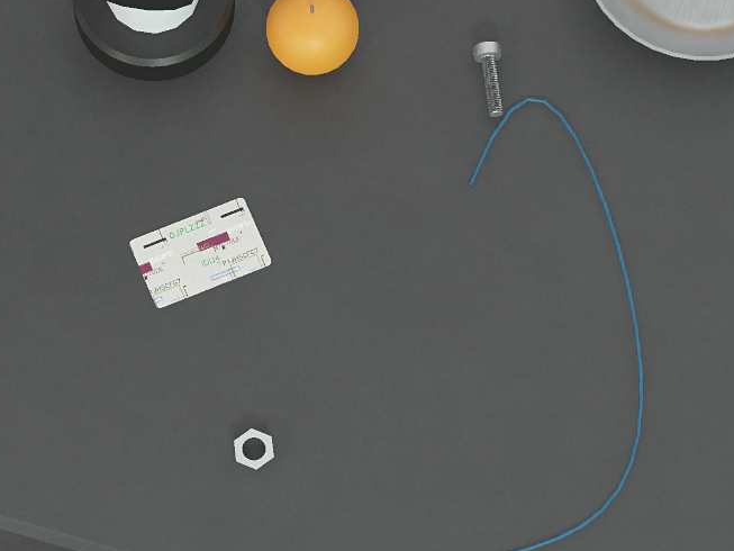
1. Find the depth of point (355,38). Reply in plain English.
Roughly 338 cm from the viewpoint.
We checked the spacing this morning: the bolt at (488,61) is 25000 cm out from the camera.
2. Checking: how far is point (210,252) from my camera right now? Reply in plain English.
Around 336 cm.
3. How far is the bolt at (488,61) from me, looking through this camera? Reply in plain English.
That 25000 cm doesn't fit this picture. I'd estimate 340 cm.
